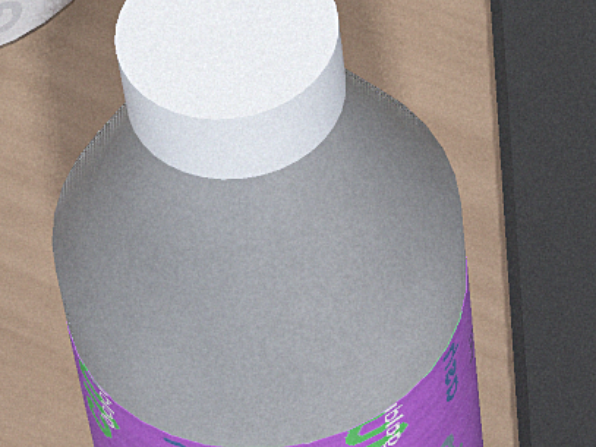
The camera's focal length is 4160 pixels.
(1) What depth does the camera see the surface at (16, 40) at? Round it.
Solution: approximately 73 cm
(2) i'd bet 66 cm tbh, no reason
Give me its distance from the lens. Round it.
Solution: approximately 73 cm
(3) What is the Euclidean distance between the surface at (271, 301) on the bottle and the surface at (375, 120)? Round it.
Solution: approximately 3 cm
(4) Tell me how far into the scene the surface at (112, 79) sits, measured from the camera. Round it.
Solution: approximately 73 cm
